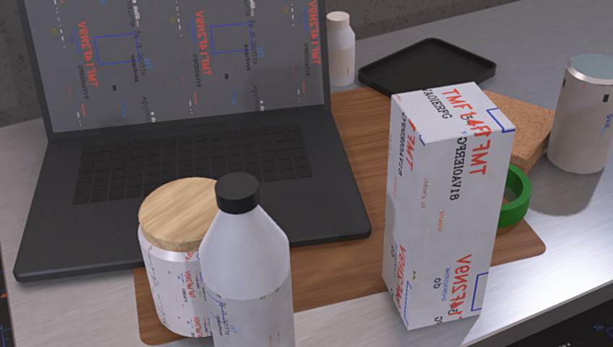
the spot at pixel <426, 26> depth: 108 centimeters
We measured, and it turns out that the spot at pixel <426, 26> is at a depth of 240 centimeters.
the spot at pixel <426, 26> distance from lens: 240 centimeters
